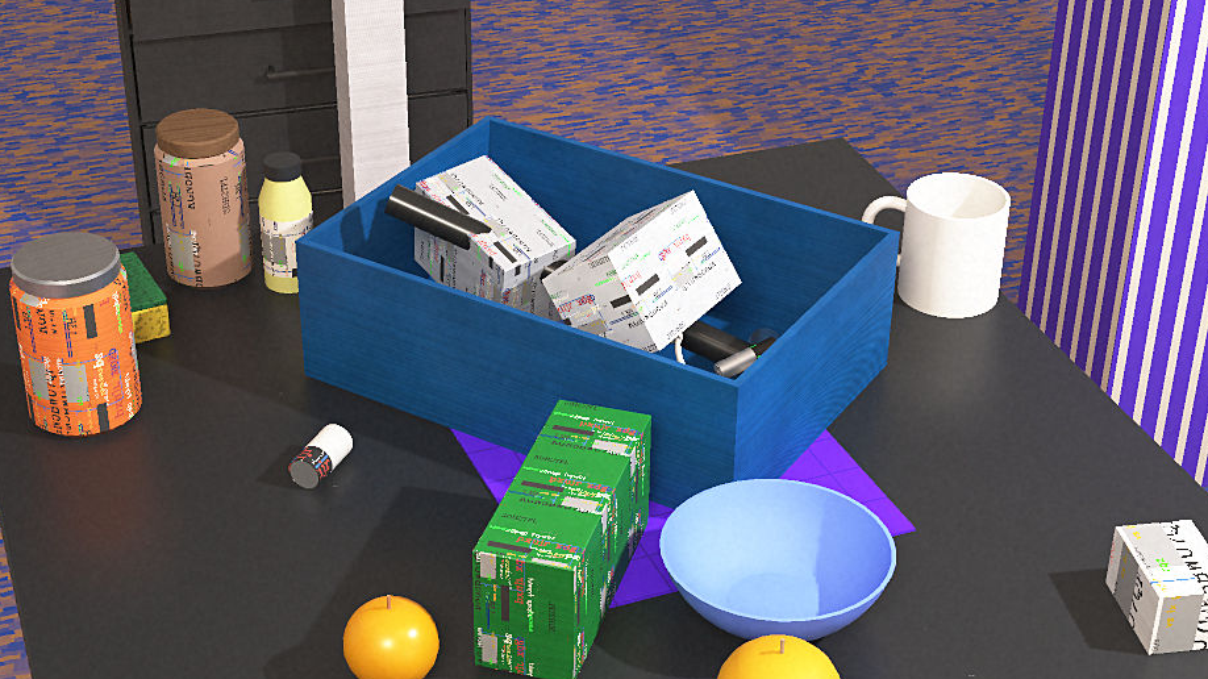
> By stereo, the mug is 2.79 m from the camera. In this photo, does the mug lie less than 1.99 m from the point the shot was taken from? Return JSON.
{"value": false}
